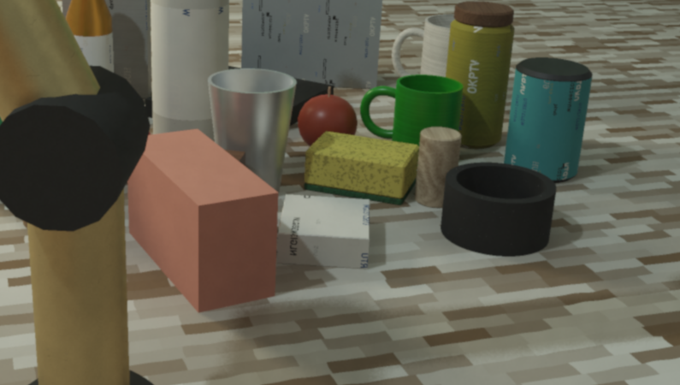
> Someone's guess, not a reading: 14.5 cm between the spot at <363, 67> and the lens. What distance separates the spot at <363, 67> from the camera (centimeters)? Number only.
125.9
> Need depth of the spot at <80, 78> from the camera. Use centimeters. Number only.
47.9
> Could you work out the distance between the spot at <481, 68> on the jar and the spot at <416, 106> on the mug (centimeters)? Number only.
9.1
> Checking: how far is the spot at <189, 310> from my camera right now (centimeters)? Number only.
72.9
